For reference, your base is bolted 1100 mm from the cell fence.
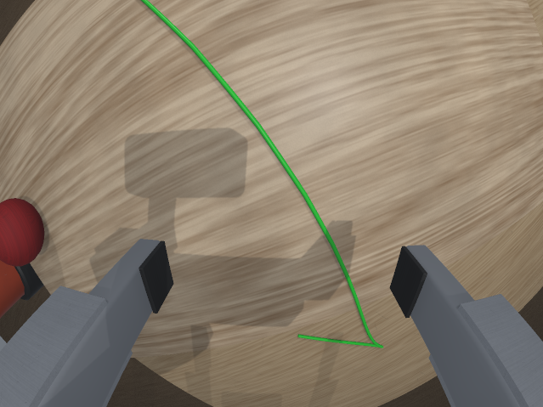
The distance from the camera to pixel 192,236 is 182 mm.
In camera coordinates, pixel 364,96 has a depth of 147 mm.
